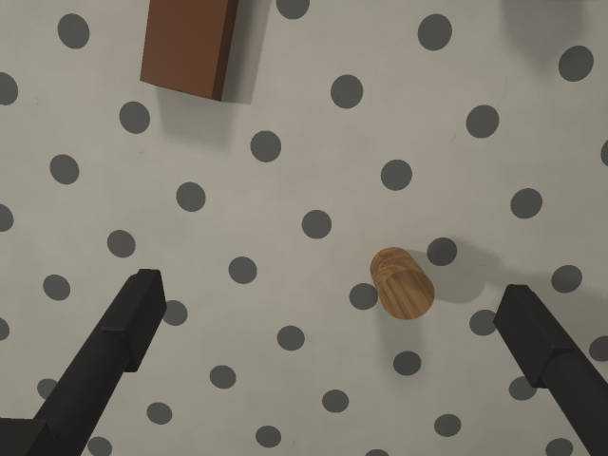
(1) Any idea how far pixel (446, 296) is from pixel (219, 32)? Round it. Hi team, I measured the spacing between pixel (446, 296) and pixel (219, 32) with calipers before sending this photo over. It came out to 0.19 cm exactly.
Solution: I think there's been a mix-up: it looks like 19 cm, not 0.19 cm.
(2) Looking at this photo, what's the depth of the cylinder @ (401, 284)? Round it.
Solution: 18 cm
